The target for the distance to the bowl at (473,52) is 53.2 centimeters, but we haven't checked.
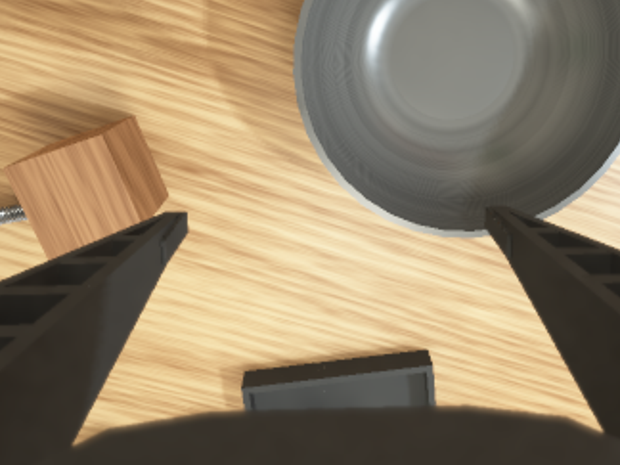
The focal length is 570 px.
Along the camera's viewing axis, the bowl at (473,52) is 24.1 centimeters out.
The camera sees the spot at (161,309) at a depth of 29.6 centimeters.
